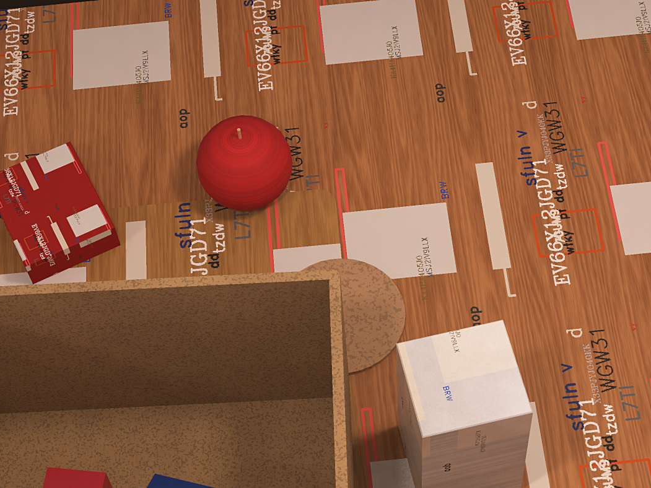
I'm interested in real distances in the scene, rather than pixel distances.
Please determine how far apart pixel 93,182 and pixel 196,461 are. 25.5cm
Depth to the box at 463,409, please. 92.4cm
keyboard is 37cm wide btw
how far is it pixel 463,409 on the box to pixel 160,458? 24cm
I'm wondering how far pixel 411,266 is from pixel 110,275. 22.5cm
